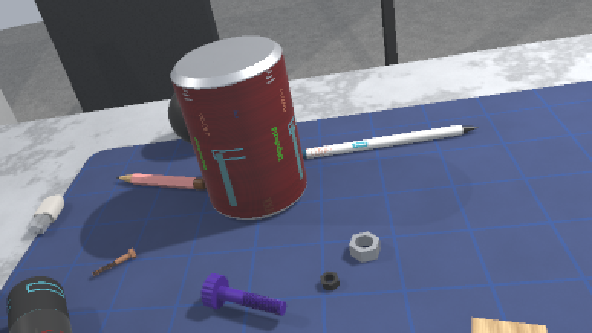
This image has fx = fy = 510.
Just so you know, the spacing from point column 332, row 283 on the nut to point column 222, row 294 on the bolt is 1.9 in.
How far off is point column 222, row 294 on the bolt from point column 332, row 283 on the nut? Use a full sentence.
Point column 332, row 283 on the nut and point column 222, row 294 on the bolt are 1.9 in apart.
